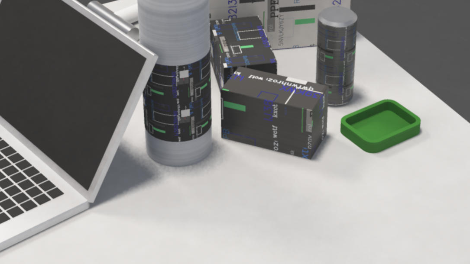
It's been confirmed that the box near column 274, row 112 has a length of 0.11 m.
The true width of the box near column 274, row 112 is 0.07 m.
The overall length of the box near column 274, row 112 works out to 0.11 m.
